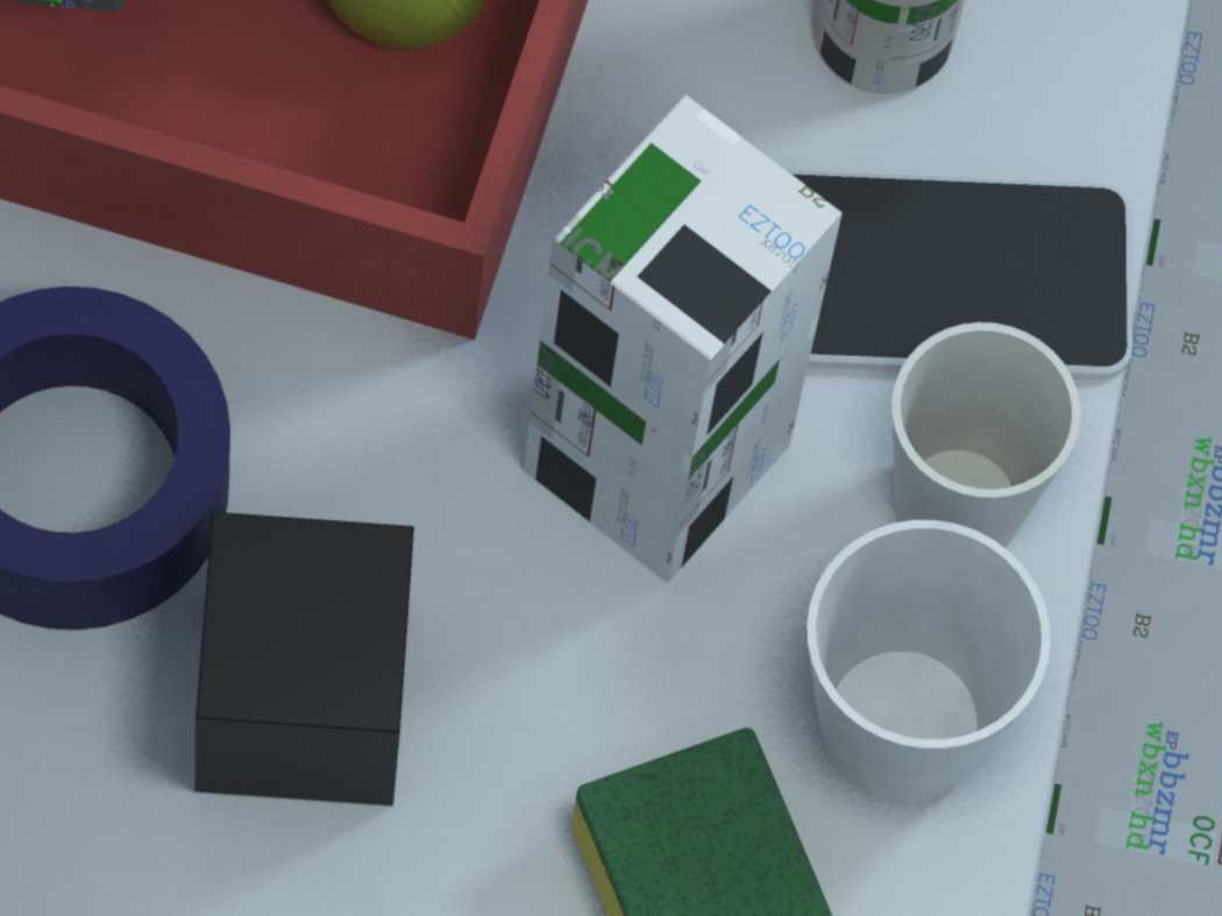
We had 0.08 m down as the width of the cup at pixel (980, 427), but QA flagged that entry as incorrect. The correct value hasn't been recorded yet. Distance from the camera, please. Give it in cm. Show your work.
Real size ≈ 6.5 cm
Edge pixels: (893, 409), (1070, 452)
Size in the image = √((1070 − 893)² + (452 − 409)²) = 182 px
Focal length ≈ 6690 px
Distance = focal length × real size ÷ size in the image = 6690 × 6.5 ÷ 182 = 238.9 cm
